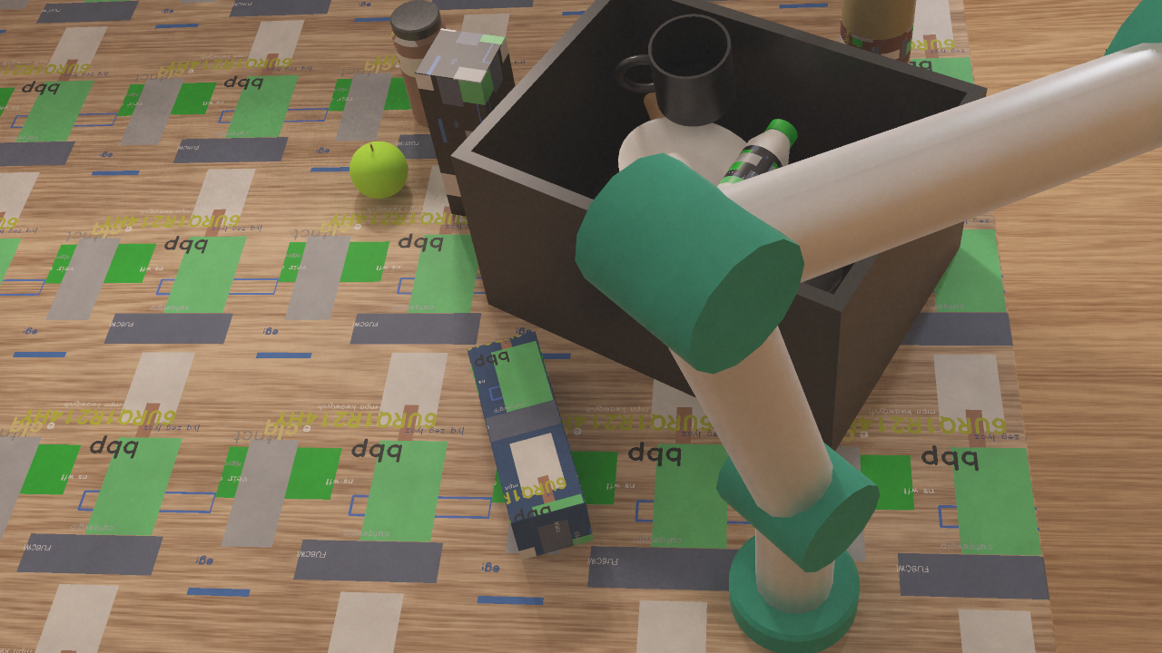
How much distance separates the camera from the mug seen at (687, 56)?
Relative to the camera, the mug seen at (687, 56) sits at a depth of 1.36m.
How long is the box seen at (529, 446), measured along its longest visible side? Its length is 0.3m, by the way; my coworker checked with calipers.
Along its longest axis, the box seen at (529, 446) measures 0.3m.
